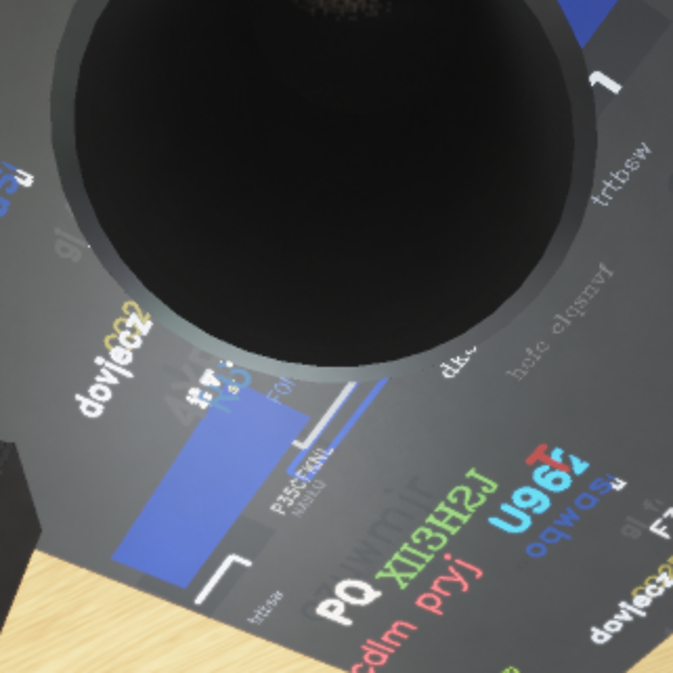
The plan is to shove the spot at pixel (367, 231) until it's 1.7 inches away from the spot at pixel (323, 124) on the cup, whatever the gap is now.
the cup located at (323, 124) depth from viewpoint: 7.6 inches
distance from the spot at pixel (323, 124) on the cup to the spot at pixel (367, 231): 1.5 inches
